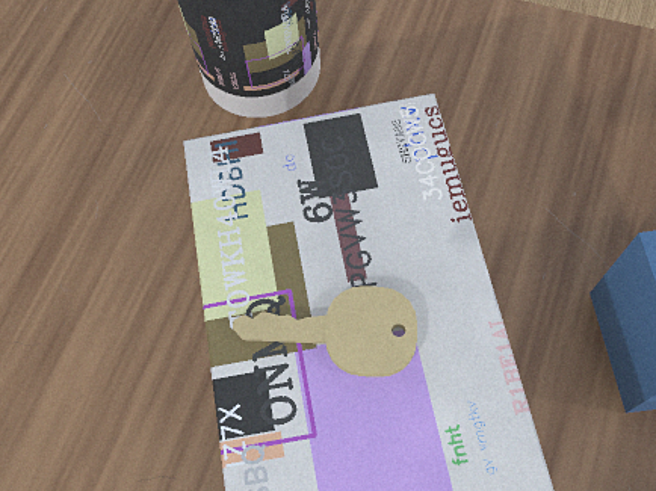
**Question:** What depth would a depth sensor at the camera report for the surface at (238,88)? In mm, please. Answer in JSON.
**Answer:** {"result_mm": 299}

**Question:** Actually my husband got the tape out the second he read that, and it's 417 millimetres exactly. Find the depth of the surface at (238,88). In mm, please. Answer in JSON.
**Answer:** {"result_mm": 417}

